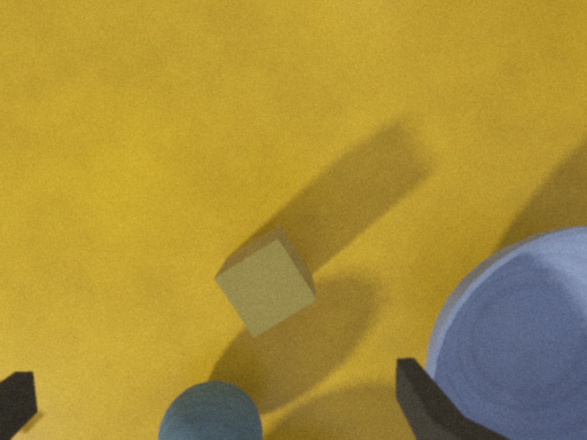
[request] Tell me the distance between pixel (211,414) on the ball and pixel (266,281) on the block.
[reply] around 75 millimetres
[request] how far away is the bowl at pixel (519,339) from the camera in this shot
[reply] around 252 millimetres
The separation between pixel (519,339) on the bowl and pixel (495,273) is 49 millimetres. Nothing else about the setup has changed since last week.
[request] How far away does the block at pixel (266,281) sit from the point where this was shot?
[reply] around 206 millimetres
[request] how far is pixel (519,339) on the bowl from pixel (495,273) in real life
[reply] 49 millimetres
